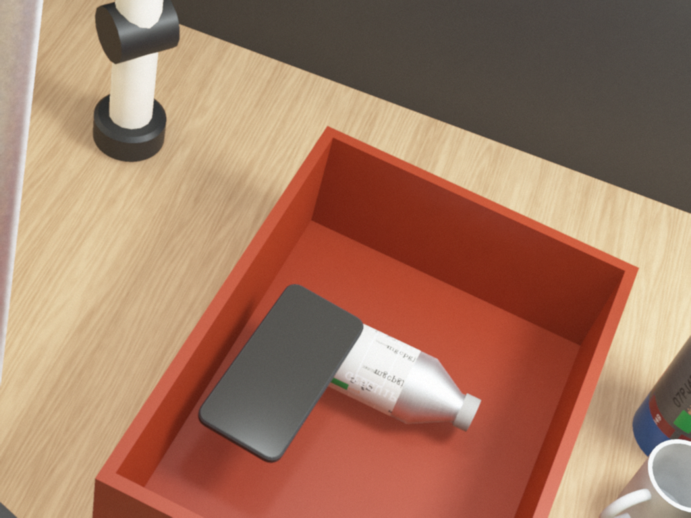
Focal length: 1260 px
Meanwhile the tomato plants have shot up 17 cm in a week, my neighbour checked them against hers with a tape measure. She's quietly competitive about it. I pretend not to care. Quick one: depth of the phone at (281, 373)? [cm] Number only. 101.7
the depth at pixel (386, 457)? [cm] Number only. 106.4
